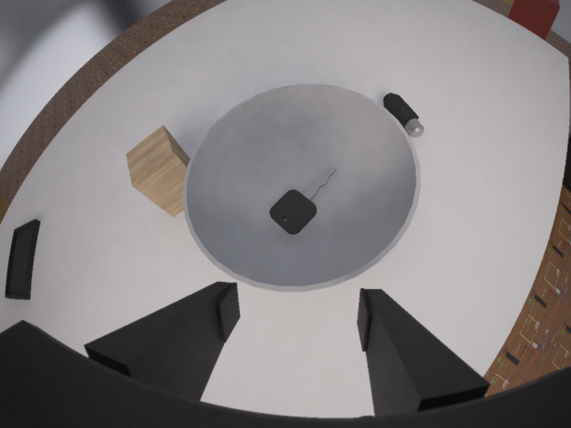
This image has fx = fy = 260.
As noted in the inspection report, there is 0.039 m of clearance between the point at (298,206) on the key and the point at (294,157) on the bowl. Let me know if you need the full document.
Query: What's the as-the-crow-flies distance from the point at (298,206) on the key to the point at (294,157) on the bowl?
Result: It comes to 0.039 m.
